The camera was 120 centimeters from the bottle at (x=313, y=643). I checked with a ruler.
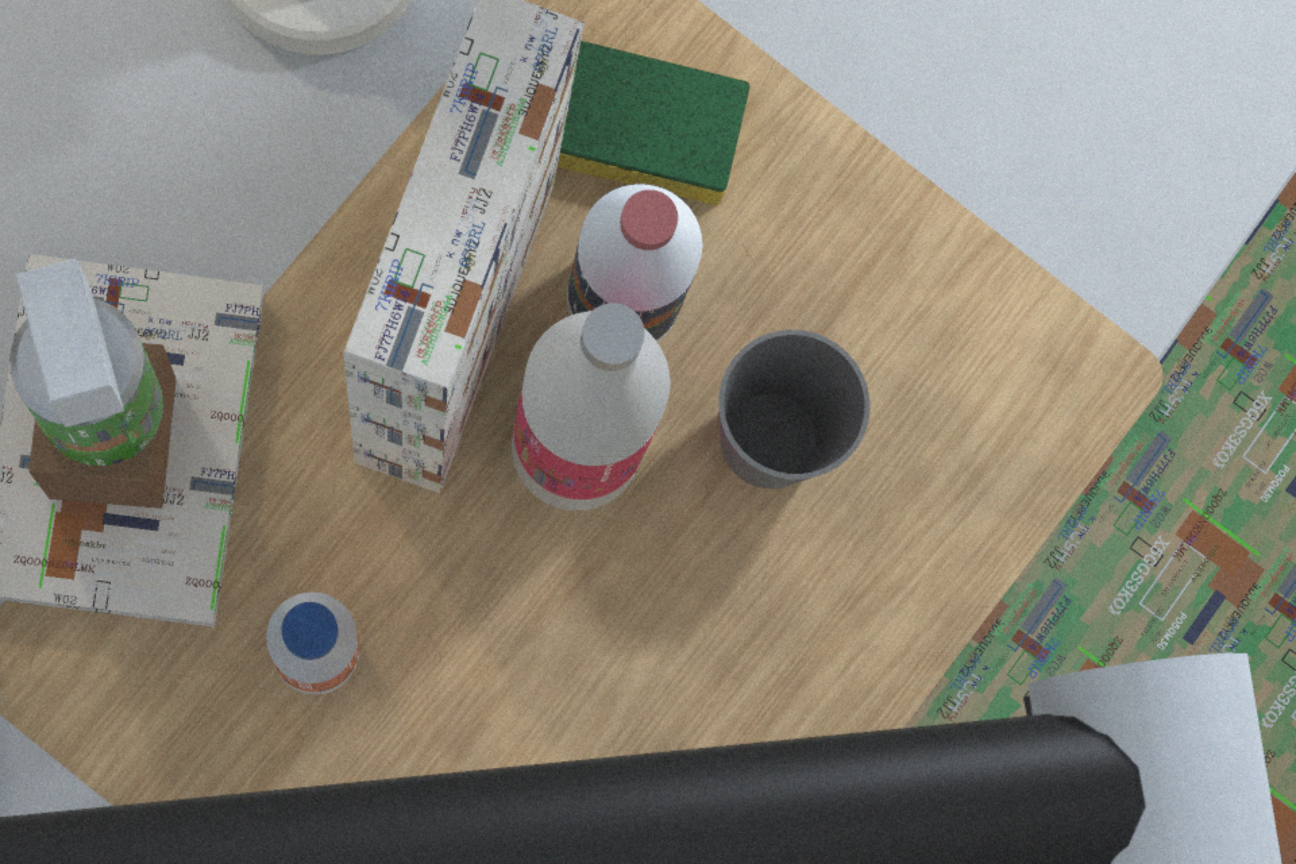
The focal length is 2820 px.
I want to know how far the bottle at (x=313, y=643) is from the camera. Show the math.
Depth = 120.0 cm (as stated)
So the depth is 120.0 cm.
